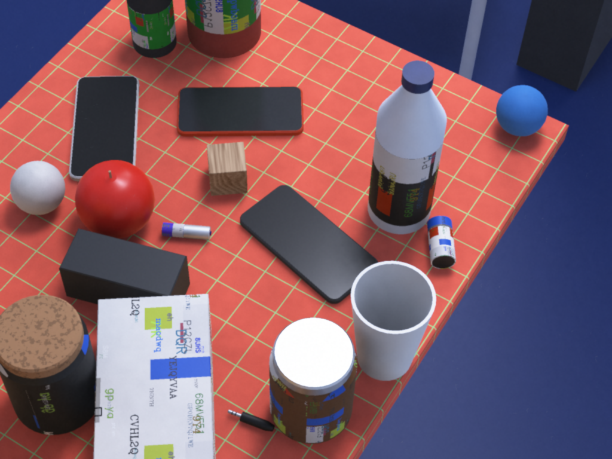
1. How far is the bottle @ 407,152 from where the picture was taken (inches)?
About 45.5 inches from the camera.
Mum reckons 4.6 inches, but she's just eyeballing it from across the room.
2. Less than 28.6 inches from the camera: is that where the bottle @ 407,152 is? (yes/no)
no
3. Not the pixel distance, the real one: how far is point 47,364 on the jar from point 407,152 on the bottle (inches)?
Just about 15.5 inches.
